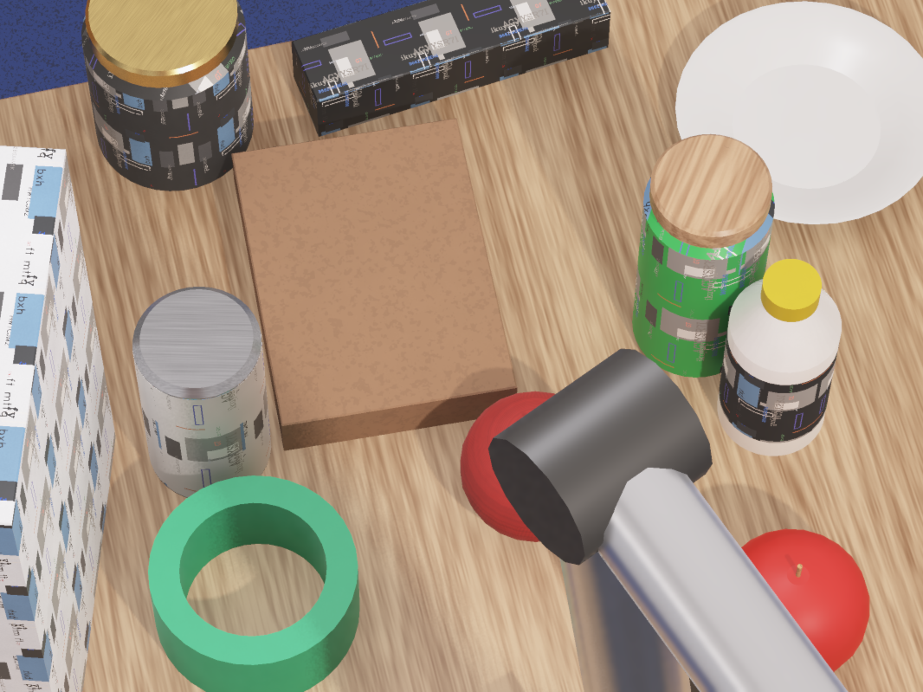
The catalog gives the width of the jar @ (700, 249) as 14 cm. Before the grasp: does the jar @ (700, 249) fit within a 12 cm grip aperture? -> no
